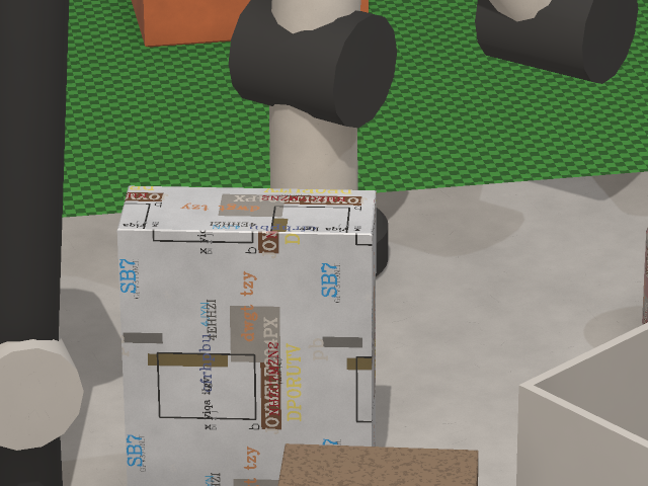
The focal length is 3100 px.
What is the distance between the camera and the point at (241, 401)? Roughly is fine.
The point at (241, 401) has a depth from the camera of 1.9m.
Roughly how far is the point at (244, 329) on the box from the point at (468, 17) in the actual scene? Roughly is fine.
Measured point to point, the point at (244, 329) on the box and the point at (468, 17) are 2.9m apart.
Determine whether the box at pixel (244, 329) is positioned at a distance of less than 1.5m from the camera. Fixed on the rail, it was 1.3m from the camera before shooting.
Yes
